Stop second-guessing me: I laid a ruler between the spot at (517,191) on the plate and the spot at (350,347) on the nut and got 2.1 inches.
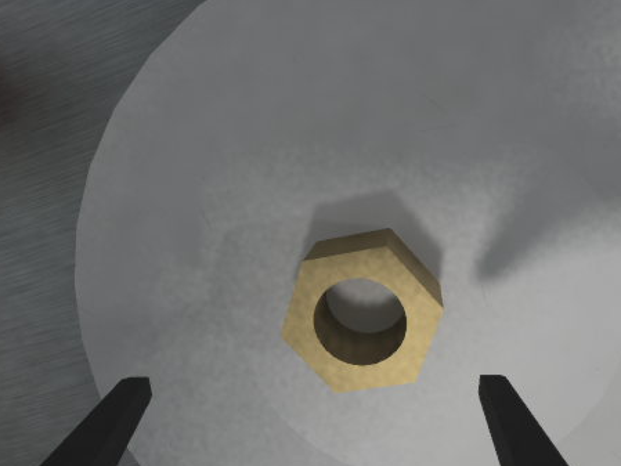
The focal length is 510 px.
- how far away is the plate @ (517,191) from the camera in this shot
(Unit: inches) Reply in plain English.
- 4.4 inches from the camera.
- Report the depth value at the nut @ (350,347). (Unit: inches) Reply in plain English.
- It's 4.7 inches away.
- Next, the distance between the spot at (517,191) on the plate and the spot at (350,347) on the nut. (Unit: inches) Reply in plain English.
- Straight line: 2.1 inches.
